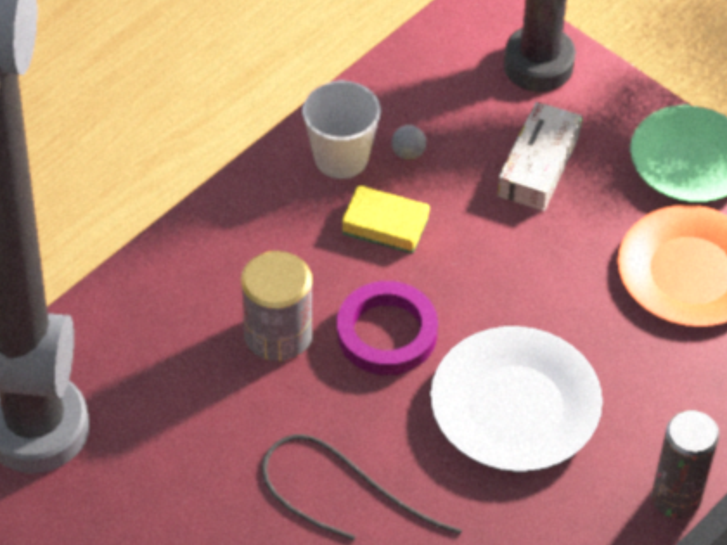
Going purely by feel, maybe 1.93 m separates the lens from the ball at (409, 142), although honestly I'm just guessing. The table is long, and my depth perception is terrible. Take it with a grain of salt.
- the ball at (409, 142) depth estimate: 2.51 m
